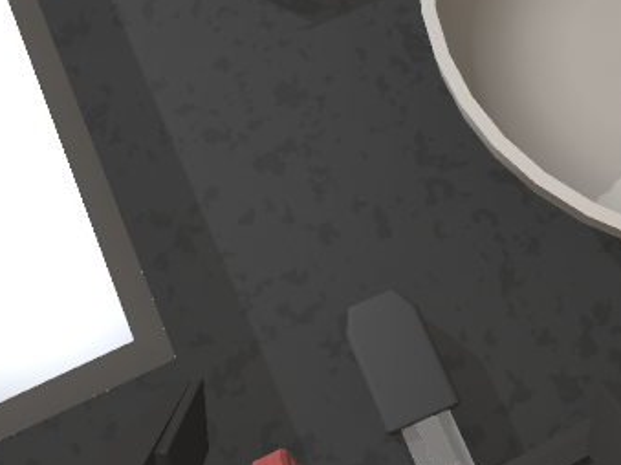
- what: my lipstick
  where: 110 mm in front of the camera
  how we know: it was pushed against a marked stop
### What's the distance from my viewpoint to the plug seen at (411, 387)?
The depth of the plug seen at (411, 387) is 136 mm.

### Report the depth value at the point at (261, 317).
In camera coordinates, the point at (261, 317) has a depth of 159 mm.

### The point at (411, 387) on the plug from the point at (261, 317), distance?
The distance from the point at (411, 387) on the plug to the point at (261, 317) is 43 mm.

